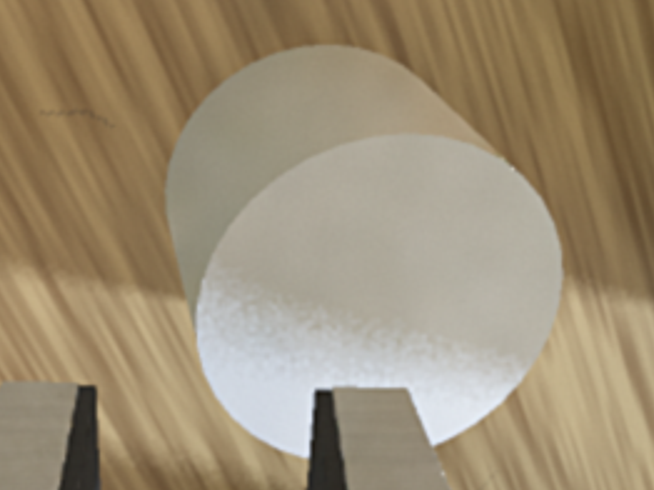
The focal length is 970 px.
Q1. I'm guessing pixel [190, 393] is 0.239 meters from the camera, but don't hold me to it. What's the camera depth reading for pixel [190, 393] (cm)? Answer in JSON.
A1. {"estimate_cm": 18.8}

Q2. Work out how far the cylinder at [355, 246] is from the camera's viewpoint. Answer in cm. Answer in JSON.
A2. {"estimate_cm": 13.4}

